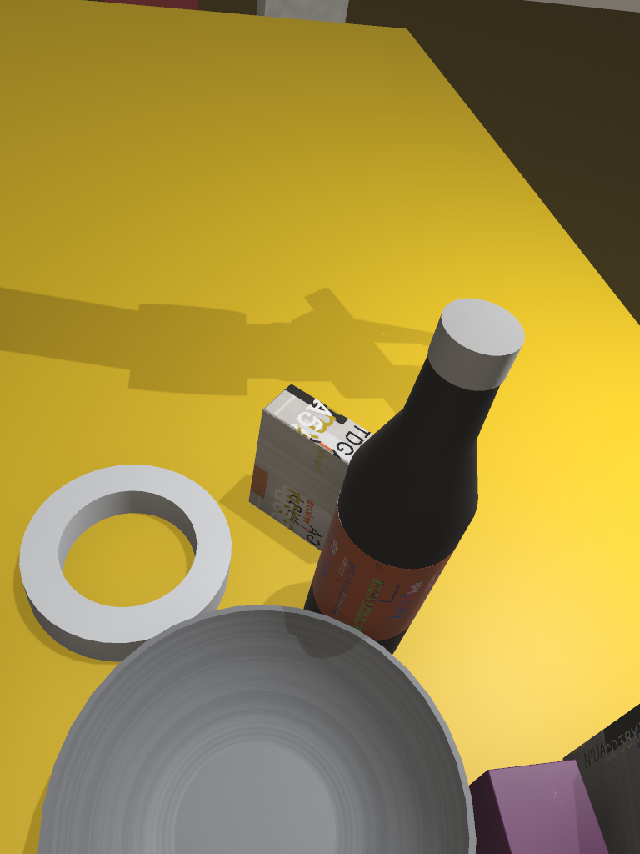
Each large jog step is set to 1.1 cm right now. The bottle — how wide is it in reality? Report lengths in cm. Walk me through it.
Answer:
Depth ≈ 29.7 cm
Opposite edges: (368, 440), (477, 496)
Span in pixels = sqrt((477 - 368)^2 + (496 - 440)^2) = 123 px
Focal length ≈ 690 px
Actual span = depth * span in pixels / focal length = 29.7 * 123 / 690 = 5.3 cm
